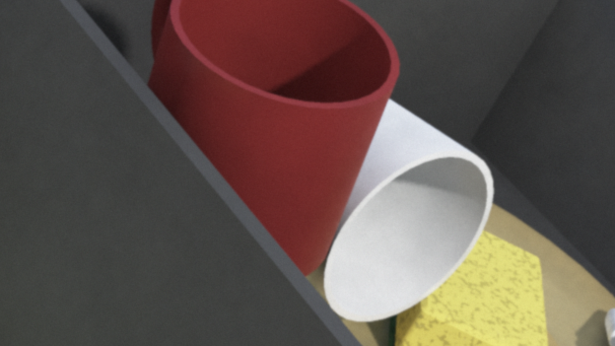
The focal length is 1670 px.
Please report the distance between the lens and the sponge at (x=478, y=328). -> 69.3 cm
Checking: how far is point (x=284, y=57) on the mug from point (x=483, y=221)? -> 12.4 cm
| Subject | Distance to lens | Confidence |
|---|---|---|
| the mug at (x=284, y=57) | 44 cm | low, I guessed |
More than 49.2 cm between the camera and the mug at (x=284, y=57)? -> yes
